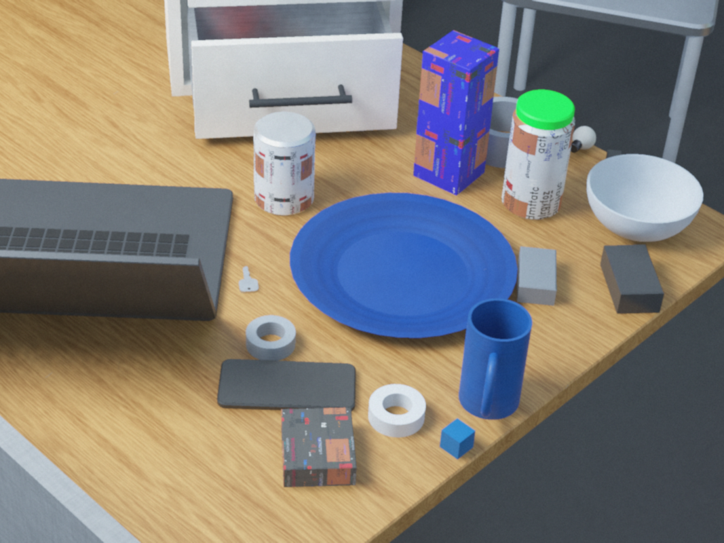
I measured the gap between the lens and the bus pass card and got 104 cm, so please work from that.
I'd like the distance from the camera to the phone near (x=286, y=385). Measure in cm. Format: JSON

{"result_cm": 148}

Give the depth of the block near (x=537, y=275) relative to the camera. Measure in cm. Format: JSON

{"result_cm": 161}

